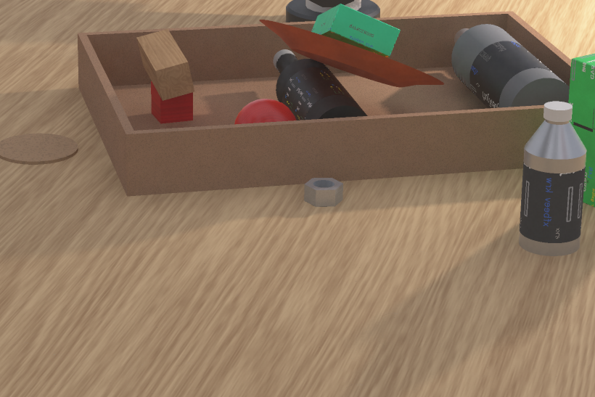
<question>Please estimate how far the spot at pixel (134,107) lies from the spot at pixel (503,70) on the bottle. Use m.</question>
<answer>0.47 metres.</answer>
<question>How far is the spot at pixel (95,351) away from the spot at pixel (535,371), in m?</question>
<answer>0.42 metres.</answer>
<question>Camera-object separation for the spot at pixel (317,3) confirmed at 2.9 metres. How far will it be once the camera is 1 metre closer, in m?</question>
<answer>1.9 metres.</answer>
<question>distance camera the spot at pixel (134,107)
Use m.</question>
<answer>2.61 metres.</answer>
